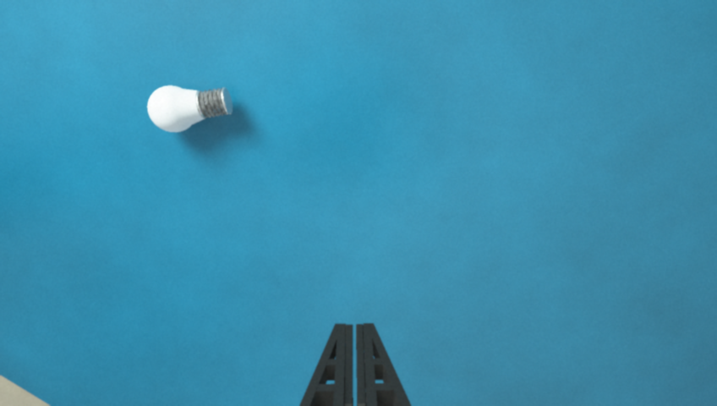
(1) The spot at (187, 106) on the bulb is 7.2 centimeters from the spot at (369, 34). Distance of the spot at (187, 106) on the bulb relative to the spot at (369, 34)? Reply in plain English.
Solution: Based on your figure, 7.2 centimeters.
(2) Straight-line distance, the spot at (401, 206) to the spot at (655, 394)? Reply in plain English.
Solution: It comes to 17.4 centimeters.
